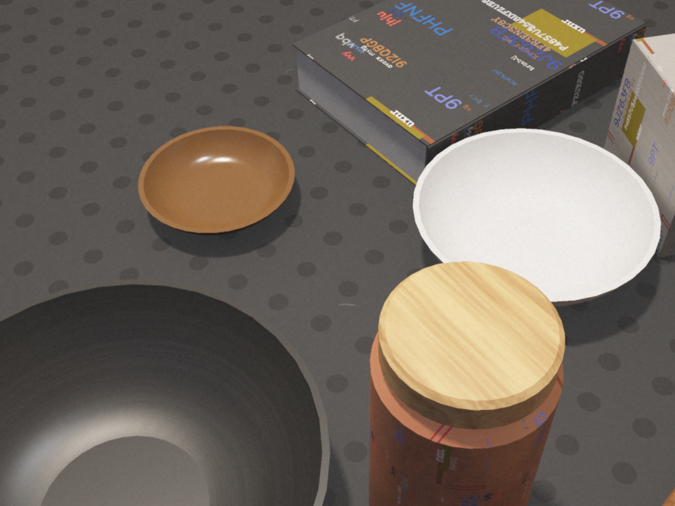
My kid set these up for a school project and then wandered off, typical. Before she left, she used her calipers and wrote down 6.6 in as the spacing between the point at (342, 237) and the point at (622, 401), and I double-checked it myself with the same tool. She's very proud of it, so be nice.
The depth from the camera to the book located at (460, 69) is 20.2 in.
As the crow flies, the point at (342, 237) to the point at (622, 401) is 6.6 in.
